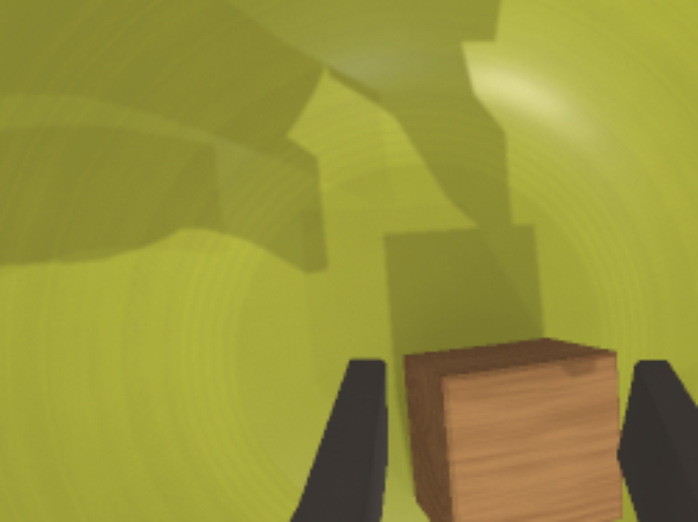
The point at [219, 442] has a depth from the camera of 5.2 inches.
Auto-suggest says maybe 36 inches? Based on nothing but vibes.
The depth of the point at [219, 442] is 5.2 inches.
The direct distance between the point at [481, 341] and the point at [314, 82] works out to 2.6 inches.
